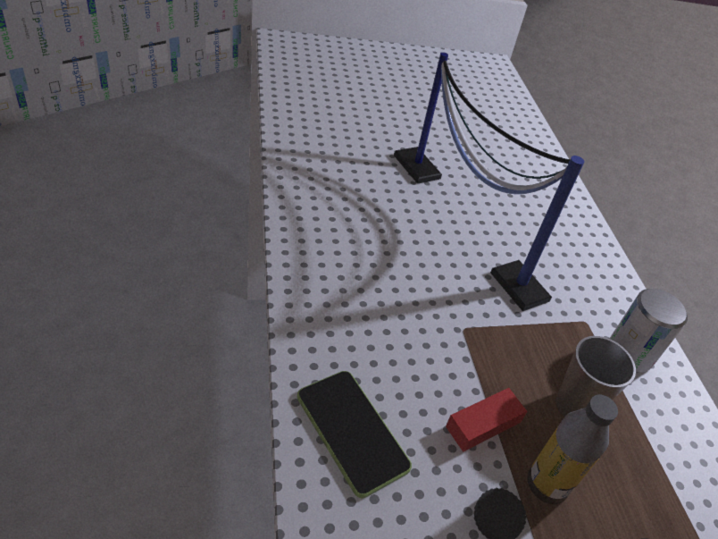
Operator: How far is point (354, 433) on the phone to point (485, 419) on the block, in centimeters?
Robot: 16.2 centimetres.
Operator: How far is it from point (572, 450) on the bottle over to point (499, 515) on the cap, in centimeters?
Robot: 11.8 centimetres.
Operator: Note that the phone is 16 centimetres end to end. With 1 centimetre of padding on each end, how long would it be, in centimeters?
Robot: 18 centimetres.
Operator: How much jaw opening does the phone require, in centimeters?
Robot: 7.7 centimetres.
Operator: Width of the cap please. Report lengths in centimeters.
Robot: 6.1 centimetres.
